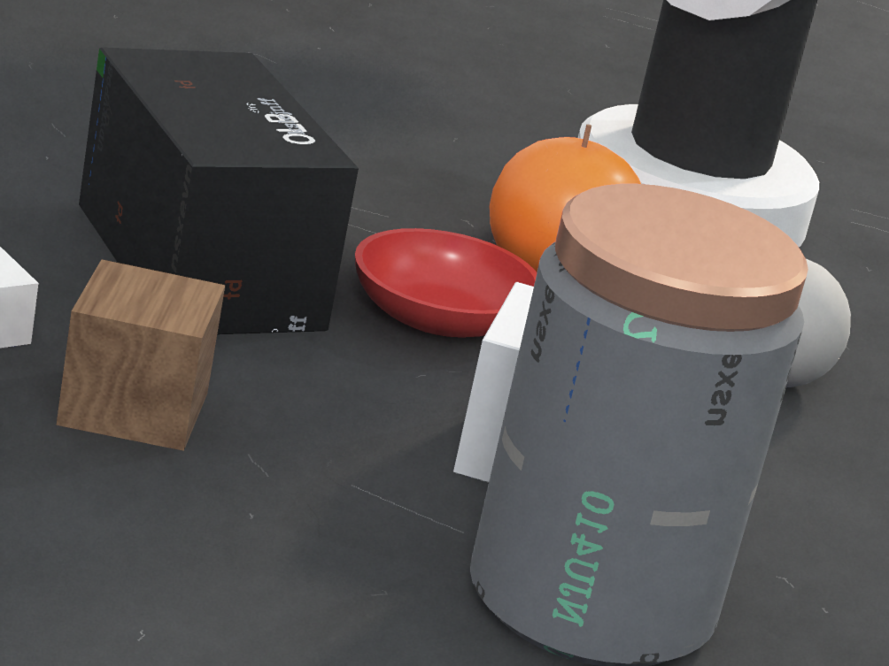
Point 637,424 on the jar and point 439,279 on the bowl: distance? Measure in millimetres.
~292 mm
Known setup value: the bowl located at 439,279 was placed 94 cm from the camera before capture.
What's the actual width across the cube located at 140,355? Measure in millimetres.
~52 mm
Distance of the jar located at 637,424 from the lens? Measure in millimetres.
~665 mm
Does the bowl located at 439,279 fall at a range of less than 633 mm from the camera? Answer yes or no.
No
